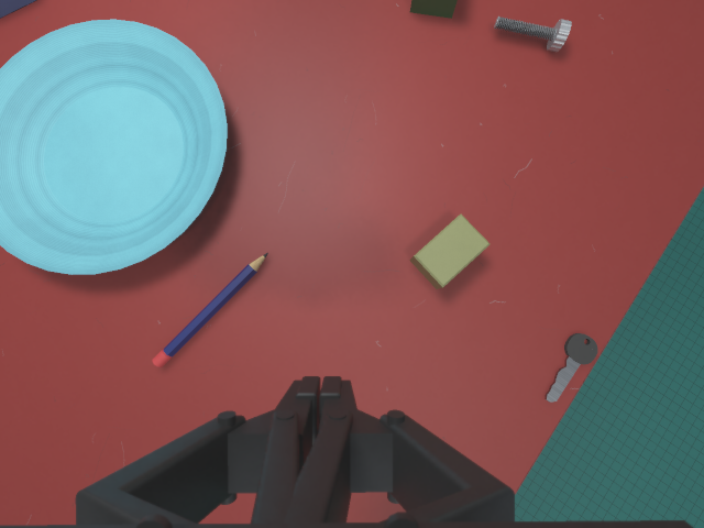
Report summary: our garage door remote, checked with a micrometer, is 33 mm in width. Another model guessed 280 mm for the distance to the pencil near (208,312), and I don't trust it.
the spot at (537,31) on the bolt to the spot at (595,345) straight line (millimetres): 225
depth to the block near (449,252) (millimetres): 222
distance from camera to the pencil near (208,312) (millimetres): 236
